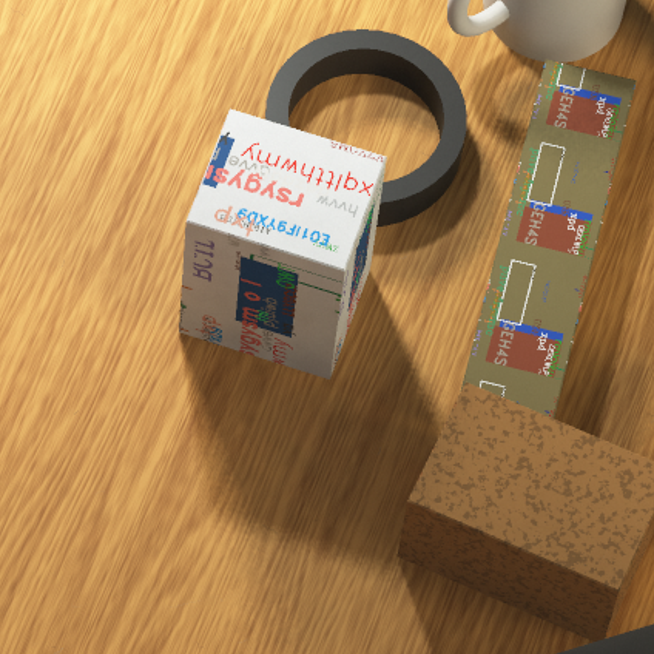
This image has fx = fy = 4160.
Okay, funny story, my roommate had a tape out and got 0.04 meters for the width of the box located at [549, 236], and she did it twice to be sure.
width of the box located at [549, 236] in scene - 0.04 meters.
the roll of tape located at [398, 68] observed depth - 1.84 meters.
